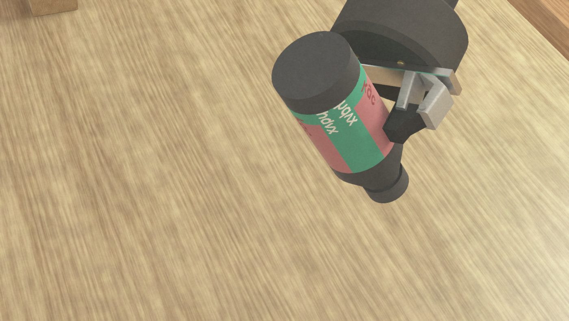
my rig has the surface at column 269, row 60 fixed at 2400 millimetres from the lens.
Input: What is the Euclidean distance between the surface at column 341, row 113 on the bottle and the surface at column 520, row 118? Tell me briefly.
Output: 1768 millimetres
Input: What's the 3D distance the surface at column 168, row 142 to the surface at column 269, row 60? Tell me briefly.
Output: 385 millimetres
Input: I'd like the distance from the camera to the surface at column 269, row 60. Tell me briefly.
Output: That's 2400 millimetres.
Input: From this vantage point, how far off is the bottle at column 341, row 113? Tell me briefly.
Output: Depth: 568 millimetres.
